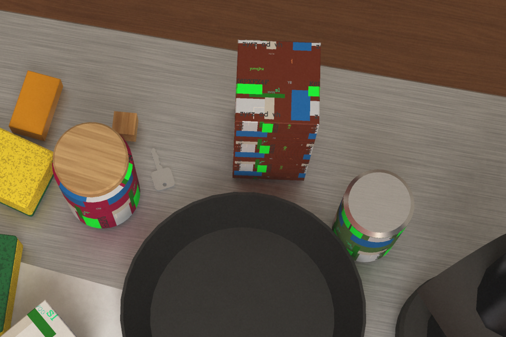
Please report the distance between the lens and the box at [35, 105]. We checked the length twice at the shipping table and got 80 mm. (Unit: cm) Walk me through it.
Real size ~ 8.0 cm (from the question)
Edge pixels: (25, 136), (46, 75)
Size in the image = sqrt((46 - 25)**2 + (136 - 75)**2) = 65 px
Focal length ~ 1150 px
Distance = focal length * real size / size in the image = 1150 * 8.0 / 65 = 141.5 cm
